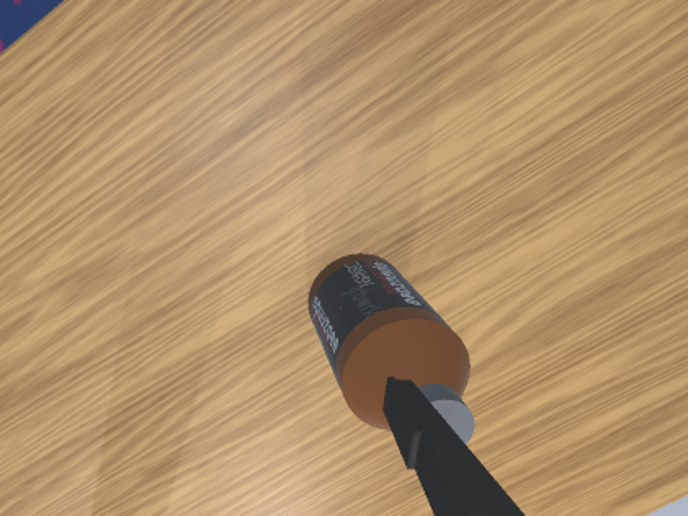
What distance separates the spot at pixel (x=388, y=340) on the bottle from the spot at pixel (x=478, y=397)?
182mm
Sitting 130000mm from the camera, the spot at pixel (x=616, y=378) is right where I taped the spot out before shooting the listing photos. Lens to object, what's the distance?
About 454mm, going by the photo. Is 130000mm a typo?
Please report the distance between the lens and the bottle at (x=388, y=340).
280mm
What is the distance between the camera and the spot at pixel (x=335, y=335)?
310mm
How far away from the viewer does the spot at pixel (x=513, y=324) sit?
421mm
